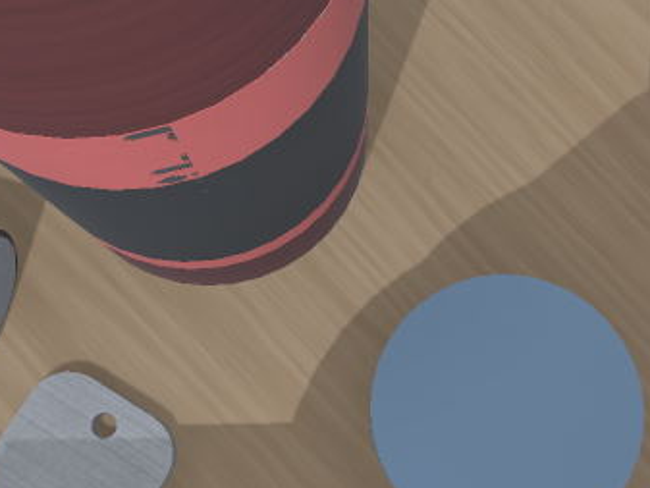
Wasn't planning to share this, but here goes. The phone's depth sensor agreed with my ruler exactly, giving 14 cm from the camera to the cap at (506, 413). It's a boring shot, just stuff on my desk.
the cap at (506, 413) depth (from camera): 14 cm
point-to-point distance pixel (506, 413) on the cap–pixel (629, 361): 2 cm
